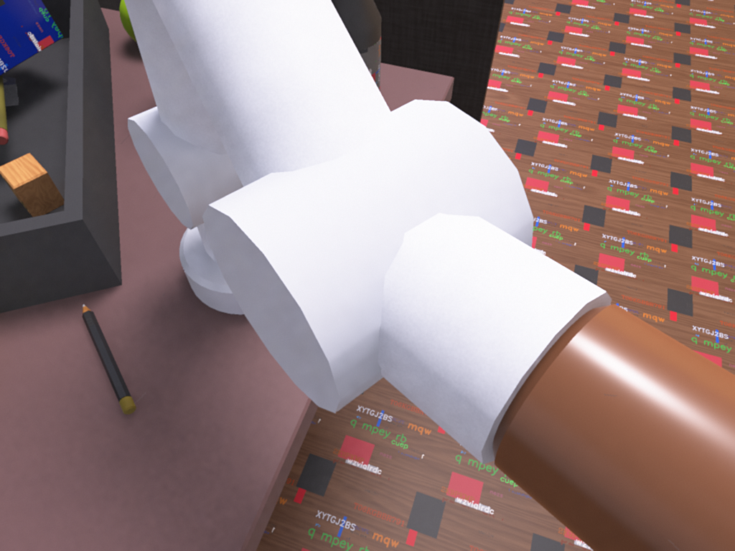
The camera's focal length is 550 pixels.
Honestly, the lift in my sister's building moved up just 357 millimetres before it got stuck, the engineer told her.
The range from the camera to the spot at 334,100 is 161 millimetres.
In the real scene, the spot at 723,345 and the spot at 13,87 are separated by 1254 millimetres, point to point.
